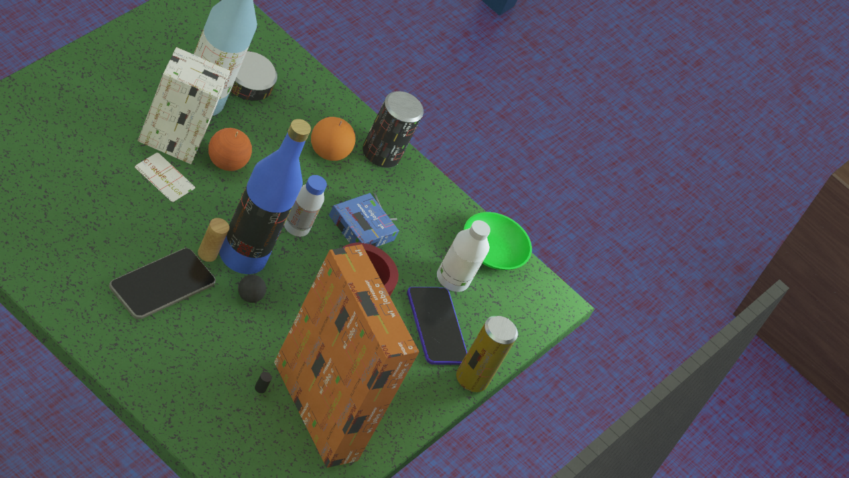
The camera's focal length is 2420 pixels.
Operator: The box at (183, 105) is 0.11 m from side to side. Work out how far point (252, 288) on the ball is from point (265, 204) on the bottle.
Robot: approx. 0.17 m
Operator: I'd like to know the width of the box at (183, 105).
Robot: 0.11 m
